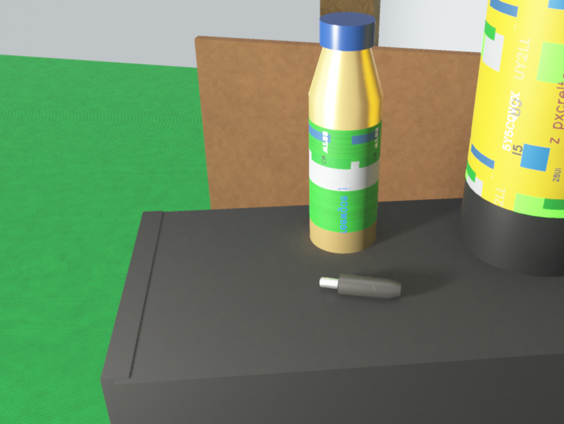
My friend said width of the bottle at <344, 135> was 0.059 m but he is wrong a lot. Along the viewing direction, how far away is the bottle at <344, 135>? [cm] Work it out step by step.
Actual size ≈ 4.1 cm
Edge pixels: (308, 132), (380, 132)
Size in the image = 380 - 308 = 72 px
Focal length ≈ 670 px
Depth = focal length * actual size / size in the image = 670 * 4.1 / 72 = 38.2 cm
